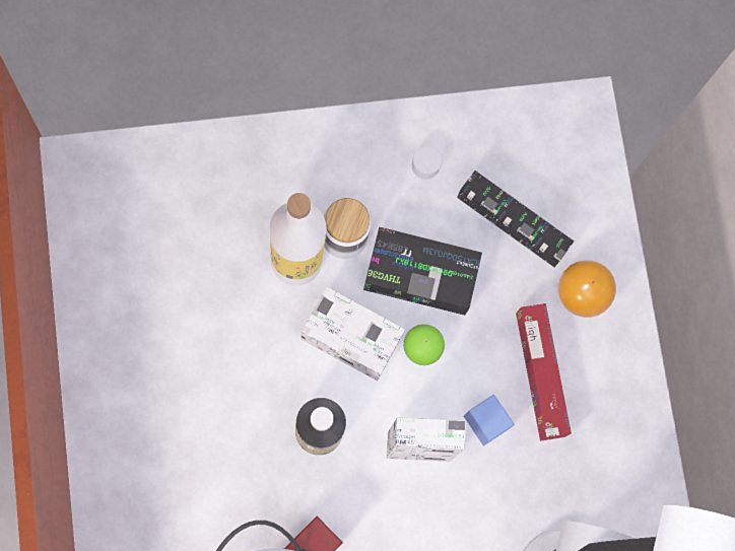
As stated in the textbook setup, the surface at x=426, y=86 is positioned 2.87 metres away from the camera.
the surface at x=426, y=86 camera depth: 2.87 metres
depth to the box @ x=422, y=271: 2.02 metres
